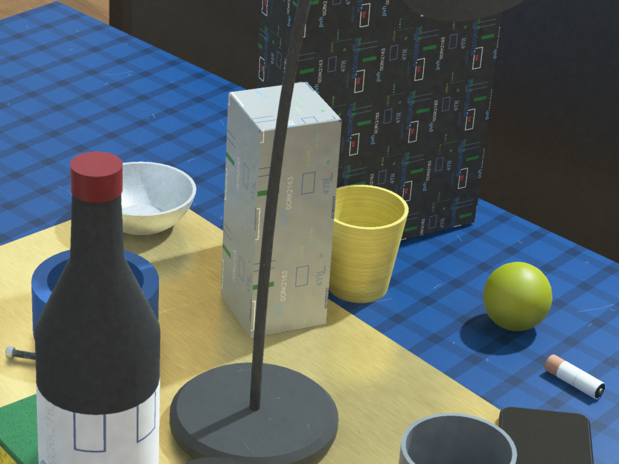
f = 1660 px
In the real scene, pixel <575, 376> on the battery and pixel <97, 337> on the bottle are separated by 18.5 in, point to point.
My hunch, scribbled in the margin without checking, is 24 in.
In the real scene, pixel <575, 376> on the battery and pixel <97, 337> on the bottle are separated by 18.5 in, point to point.
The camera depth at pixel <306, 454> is 47 in.
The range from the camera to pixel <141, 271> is 52.2 in.
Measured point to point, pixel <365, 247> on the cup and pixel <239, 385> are 7 in apart.
